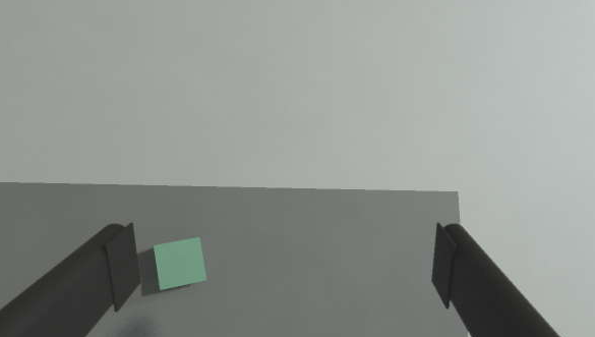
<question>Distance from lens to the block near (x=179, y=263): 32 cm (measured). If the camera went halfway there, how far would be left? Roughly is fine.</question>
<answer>16 cm</answer>
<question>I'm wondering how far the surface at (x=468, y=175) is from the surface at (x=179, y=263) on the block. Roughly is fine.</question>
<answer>30 cm</answer>
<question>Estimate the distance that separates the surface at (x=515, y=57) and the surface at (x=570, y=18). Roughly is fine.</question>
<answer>11 cm</answer>
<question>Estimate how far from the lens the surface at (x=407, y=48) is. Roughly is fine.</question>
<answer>44 cm</answer>
